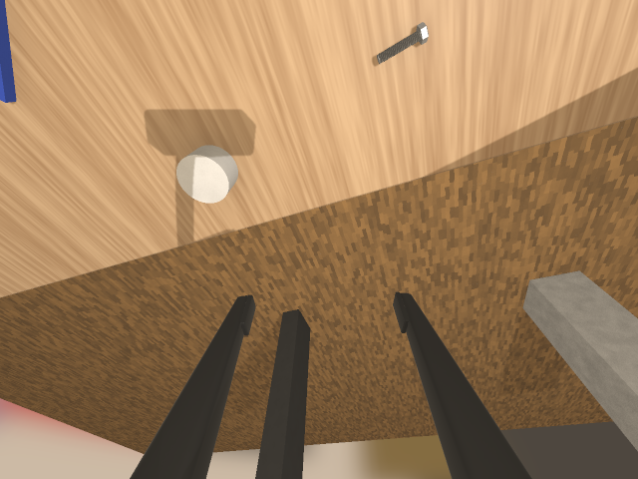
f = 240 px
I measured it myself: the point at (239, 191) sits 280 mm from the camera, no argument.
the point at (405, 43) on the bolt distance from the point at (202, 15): 161 mm.
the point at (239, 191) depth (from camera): 280 mm.
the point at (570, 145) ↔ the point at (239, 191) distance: 1874 mm.
